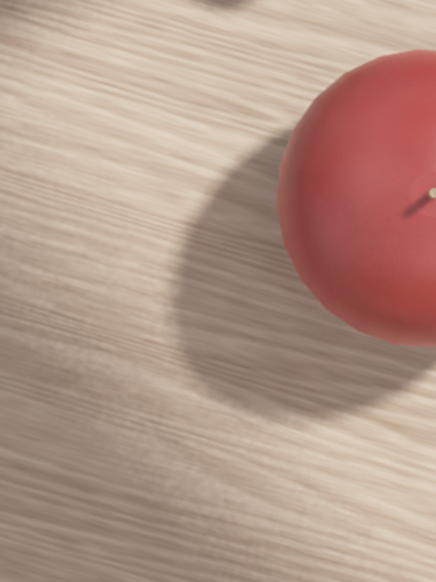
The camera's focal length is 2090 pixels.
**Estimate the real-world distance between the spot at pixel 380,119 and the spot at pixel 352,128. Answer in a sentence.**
In the real scene, the spot at pixel 380,119 and the spot at pixel 352,128 are separated by 0.8 centimetres, point to point.

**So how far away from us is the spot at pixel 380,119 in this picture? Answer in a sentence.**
Along the camera's viewing axis, the spot at pixel 380,119 is 55.4 centimetres out.

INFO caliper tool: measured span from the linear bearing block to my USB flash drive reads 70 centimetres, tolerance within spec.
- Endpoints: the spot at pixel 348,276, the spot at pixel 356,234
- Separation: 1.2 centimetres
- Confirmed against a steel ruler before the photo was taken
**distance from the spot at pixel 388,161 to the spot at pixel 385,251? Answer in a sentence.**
In the real scene, the spot at pixel 388,161 and the spot at pixel 385,251 are separated by 2.2 centimetres, point to point.

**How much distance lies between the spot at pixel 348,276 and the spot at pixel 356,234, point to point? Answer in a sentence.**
Going straight from the spot at pixel 348,276 to the spot at pixel 356,234 covers 1.2 centimetres.

